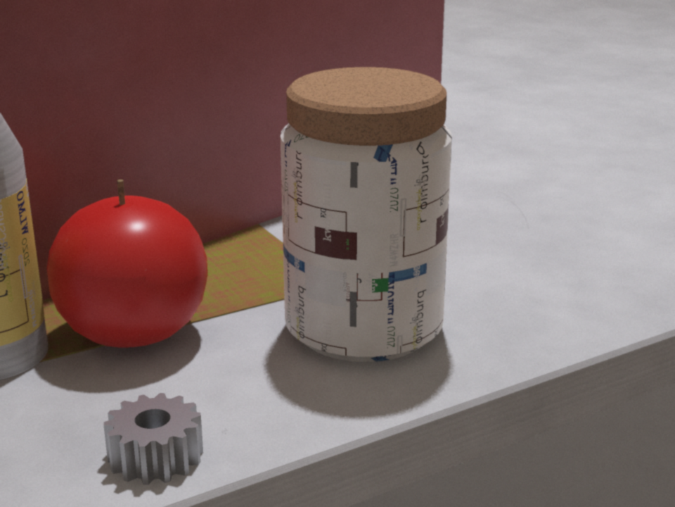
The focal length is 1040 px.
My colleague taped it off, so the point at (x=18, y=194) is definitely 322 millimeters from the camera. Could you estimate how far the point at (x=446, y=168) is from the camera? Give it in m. approximately 0.332 meters
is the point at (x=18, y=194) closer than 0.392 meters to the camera yes
